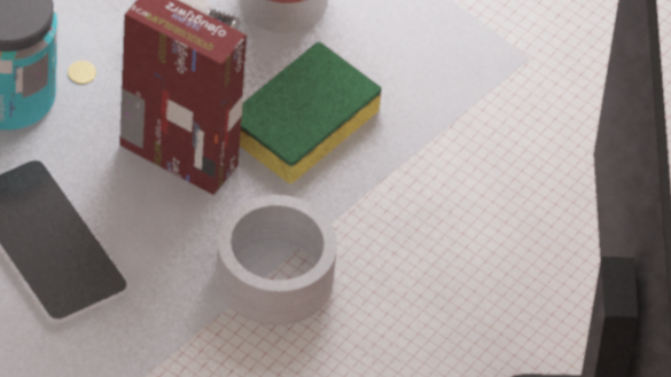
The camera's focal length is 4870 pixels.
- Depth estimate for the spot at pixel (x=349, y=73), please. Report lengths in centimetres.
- 407 centimetres
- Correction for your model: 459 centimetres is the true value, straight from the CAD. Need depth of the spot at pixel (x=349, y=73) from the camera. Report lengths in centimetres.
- 459 centimetres
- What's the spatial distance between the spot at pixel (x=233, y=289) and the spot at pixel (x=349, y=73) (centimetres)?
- 27 centimetres
